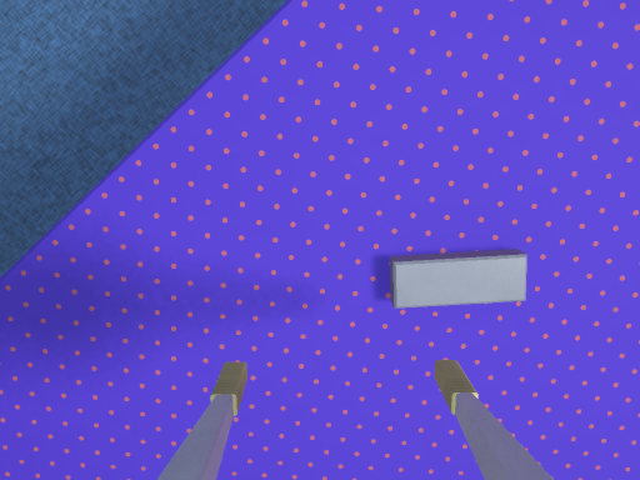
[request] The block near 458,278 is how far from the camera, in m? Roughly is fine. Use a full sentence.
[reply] The distance from the camera to the block near 458,278 is 0.23 metres.
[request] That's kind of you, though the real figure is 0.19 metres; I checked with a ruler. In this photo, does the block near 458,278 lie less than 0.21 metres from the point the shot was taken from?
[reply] yes
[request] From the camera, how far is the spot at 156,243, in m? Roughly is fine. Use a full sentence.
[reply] Seen from the camera, the spot at 156,243 lies at a depth of 0.2 metres.
